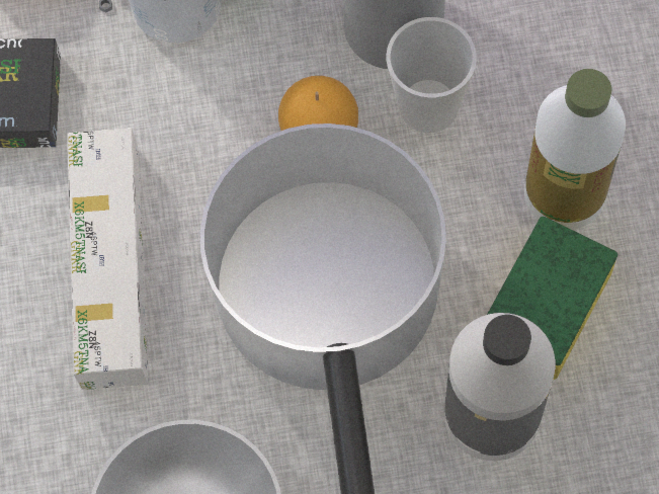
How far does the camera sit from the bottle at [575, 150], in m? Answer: I'd say 1.25 metres.
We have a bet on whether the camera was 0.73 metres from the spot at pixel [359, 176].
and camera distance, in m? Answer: I'd estimate 1.36 metres.
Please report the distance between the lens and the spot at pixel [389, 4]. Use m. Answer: I'd say 1.32 metres.
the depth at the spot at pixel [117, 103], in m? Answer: It's 1.41 metres away.
